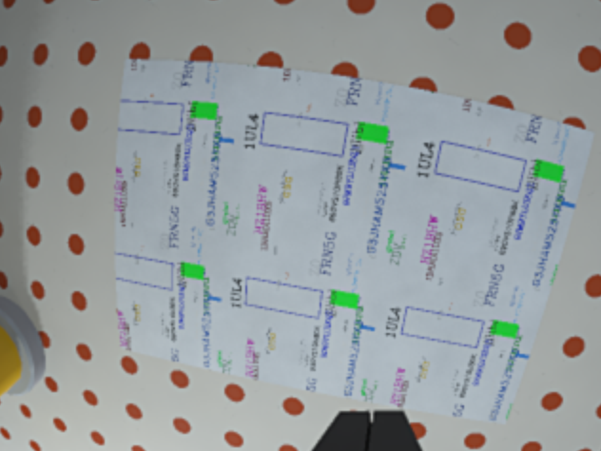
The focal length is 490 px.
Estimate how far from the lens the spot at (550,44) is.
243 mm.

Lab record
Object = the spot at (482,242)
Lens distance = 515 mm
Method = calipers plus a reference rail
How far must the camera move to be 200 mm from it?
315 mm.

